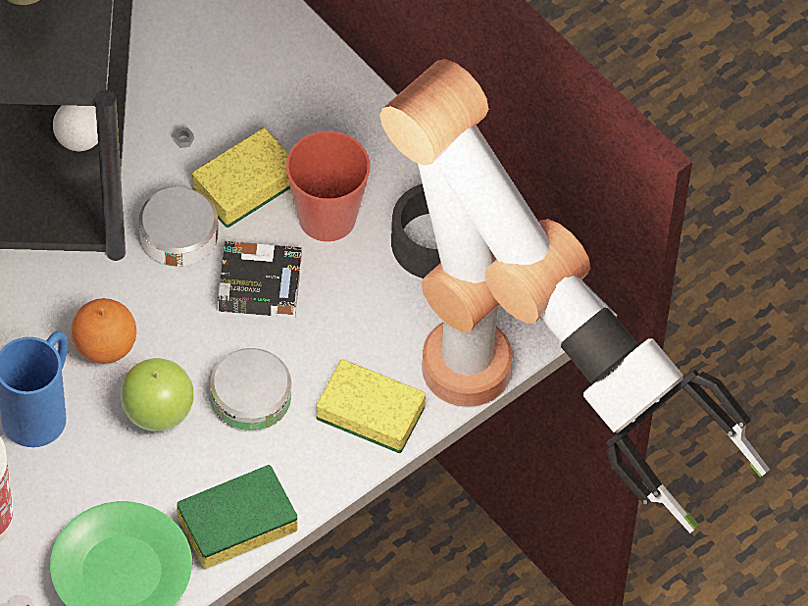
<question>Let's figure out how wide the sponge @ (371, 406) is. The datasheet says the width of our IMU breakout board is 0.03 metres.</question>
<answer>0.07 metres.</answer>
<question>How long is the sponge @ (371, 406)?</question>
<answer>0.1 metres.</answer>
